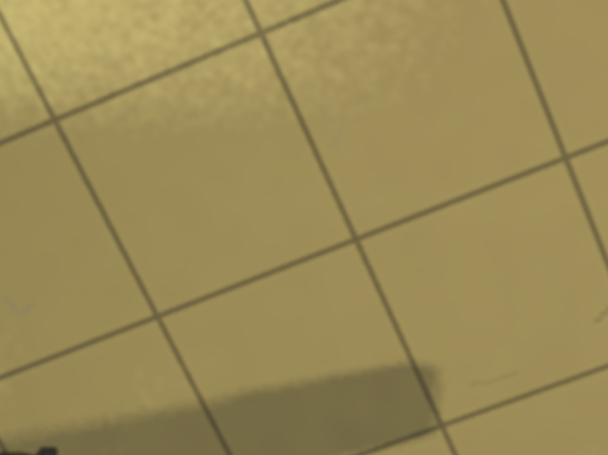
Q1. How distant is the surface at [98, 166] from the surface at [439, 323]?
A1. About 2.5 inches

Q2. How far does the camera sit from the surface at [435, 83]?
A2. About 6.2 inches

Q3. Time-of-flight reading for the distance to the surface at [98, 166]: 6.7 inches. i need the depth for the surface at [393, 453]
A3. About 7.1 inches

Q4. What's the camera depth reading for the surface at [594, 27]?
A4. About 5.9 inches

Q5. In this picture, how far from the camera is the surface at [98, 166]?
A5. 6.7 inches

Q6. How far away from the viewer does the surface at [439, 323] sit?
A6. About 6.7 inches

